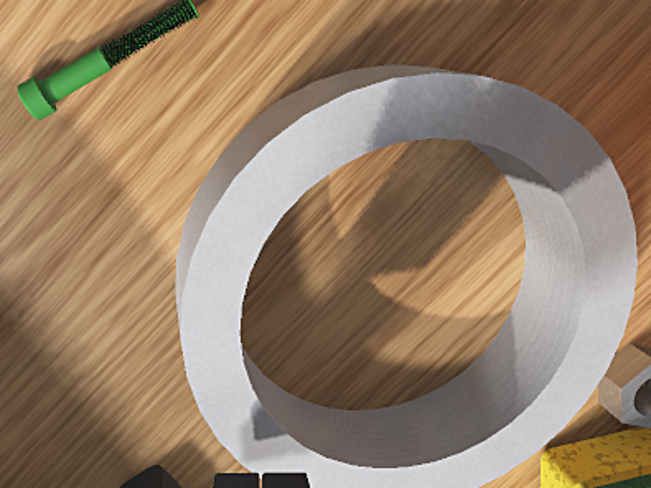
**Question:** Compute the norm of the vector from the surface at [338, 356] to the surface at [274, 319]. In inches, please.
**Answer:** 0.8 inches

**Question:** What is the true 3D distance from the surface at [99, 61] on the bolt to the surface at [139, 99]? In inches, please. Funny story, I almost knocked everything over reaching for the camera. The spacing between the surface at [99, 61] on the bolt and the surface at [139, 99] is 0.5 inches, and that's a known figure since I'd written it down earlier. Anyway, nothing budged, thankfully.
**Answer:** 0.5 inches

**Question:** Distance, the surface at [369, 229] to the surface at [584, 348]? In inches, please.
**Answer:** 2.2 inches

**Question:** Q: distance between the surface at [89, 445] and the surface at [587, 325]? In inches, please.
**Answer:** 4.9 inches

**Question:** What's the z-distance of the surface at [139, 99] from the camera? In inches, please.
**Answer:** 5.4 inches

